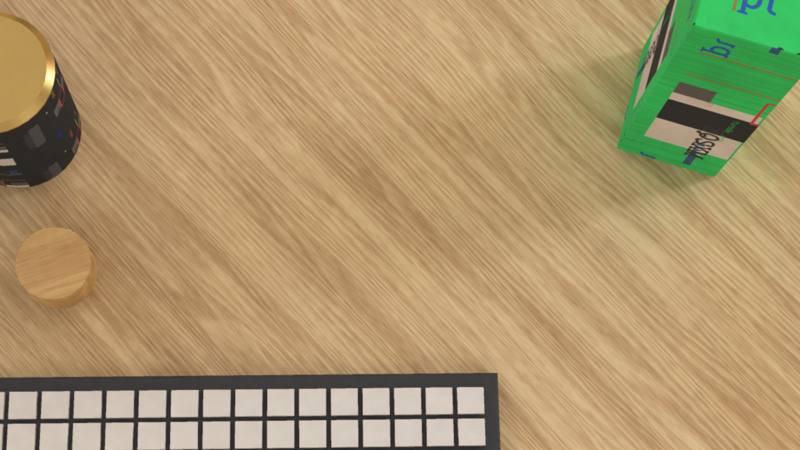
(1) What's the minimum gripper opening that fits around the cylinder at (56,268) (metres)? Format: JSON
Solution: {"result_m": 0.045}
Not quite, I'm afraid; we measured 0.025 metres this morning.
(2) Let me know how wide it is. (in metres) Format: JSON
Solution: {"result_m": 0.025}
